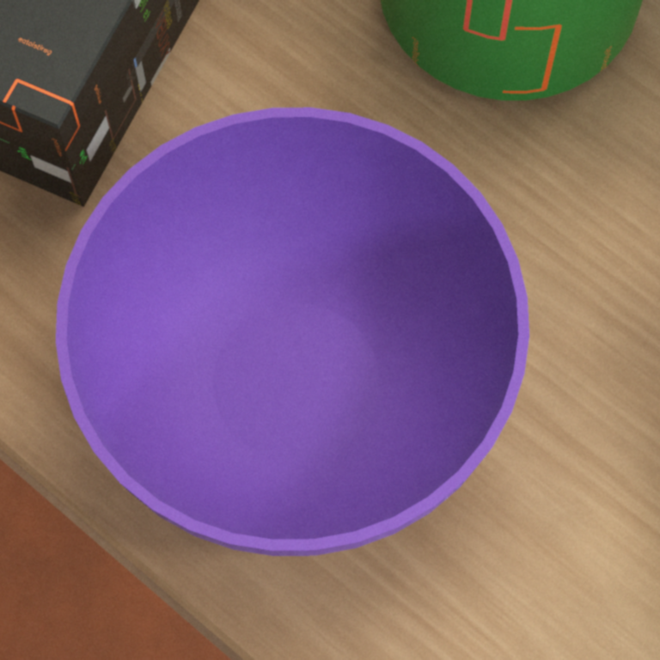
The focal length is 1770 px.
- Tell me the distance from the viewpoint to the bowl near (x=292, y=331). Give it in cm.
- 54.1 centimetres
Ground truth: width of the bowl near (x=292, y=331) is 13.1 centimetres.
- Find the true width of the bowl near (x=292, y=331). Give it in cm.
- 13.1 centimetres
